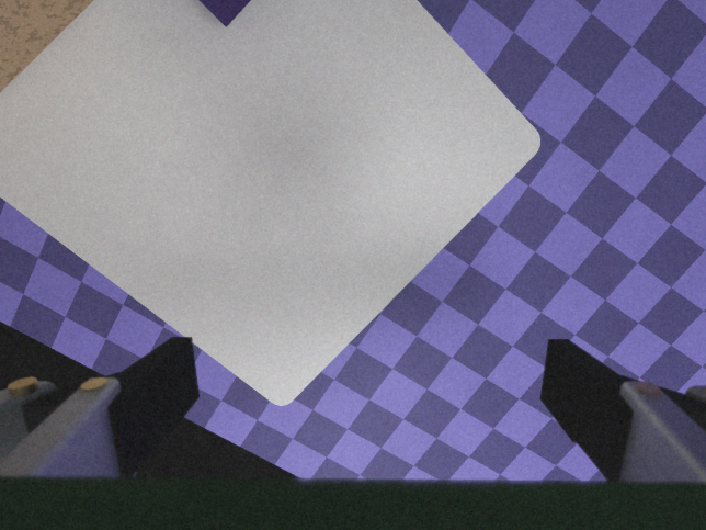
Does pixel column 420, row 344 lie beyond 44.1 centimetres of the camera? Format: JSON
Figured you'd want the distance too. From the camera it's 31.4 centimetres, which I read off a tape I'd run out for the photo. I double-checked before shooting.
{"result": false}
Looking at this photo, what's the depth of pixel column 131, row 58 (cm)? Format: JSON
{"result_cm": 27.1}
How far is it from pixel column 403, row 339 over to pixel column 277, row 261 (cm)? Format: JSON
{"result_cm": 12.5}
